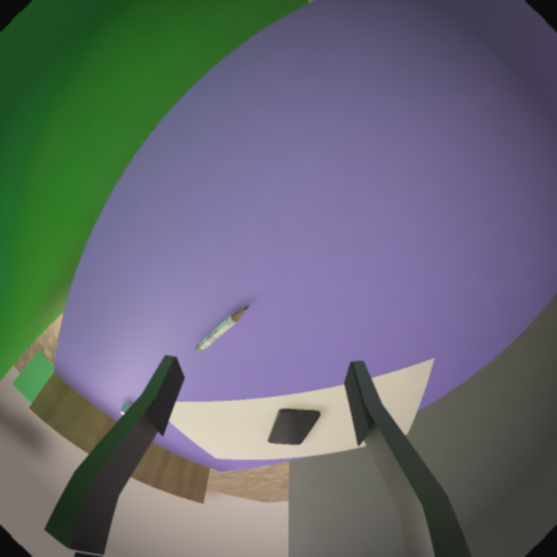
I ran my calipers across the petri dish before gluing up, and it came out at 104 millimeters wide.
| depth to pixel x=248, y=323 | 239 millimeters |
